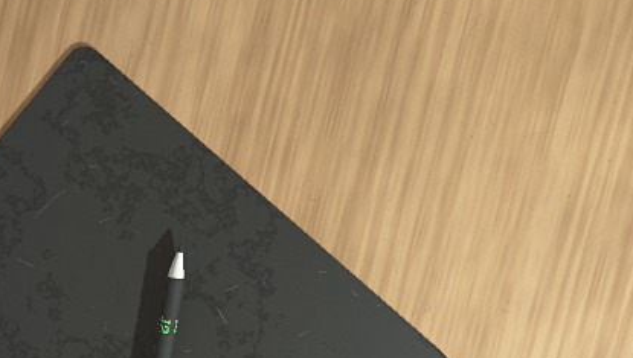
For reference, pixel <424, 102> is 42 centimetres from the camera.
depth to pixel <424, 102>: 42 centimetres
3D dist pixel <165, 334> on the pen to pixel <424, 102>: 22.5 centimetres
